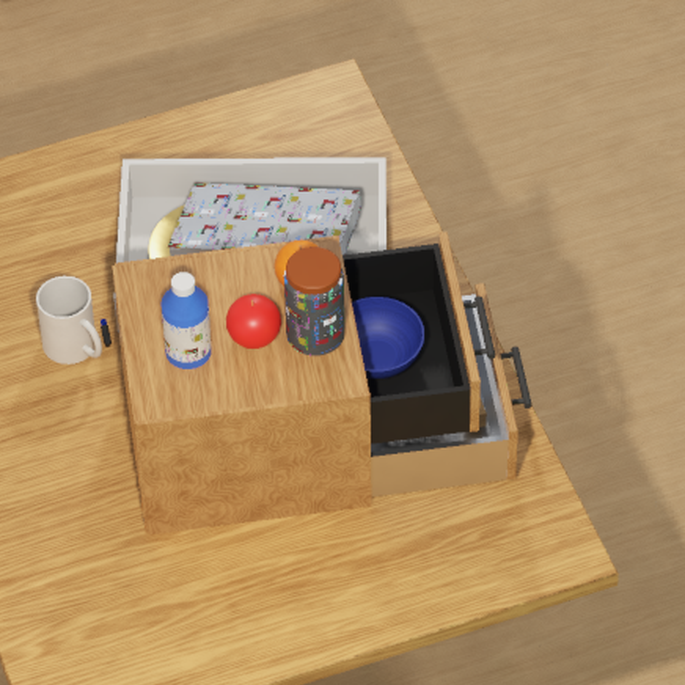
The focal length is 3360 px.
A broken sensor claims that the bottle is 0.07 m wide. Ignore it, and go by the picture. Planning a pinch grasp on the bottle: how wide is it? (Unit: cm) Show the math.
Depth ≈ 432.4 cm
Endpoints: (164, 322), (208, 318)
Span in the image = √((208 - 164)² + (322 - 318)²) = 44 px
Real span = depth × span in the image / focal length = 432.4 × 44 / 3360 = 5.7 cm
